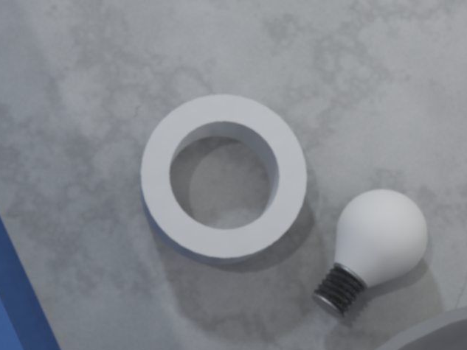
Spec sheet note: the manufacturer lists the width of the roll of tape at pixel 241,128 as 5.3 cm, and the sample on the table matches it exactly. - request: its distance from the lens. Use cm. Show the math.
Real span = 5.3 cm (given)
Edge pixels: (161, 238), (281, 119)
Span in pixels = sqrt((281 - 161)**2 + (238 - 119)**2) = 169 px
Focal length ~ 960 px
Depth = focal length * real span / span in pixels = 960 * 5.3 / 169 = 30.1 cm
